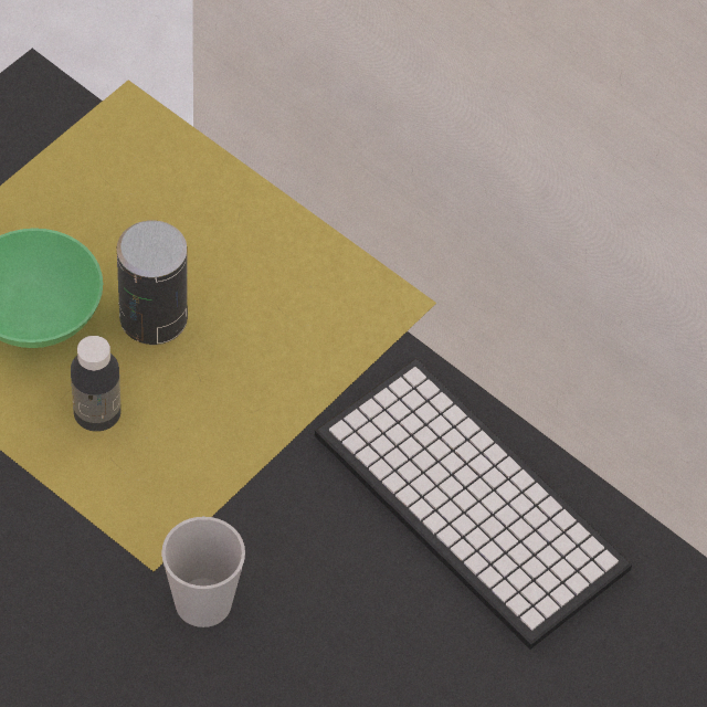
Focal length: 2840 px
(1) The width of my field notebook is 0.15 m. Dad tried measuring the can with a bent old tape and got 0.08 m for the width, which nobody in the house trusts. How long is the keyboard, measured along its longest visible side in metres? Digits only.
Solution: 0.3
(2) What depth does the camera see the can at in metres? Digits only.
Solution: 2.66
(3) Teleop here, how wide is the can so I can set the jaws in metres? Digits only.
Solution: 0.06
